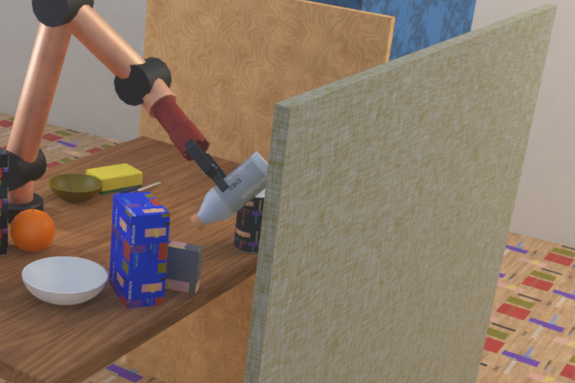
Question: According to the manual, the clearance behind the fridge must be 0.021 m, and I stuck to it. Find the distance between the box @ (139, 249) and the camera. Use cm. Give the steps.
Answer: Actual size ≈ 19.3 cm
Edges: (136, 307), (142, 192)
Apparent size = sqrt((142 - 136)^2 + (307 - 192)^2) = 115 px
Focal length ≈ 990 px
Distance = focal length * actual size / apparent size = 990 * 19.3 / 115 = 166.1 cm
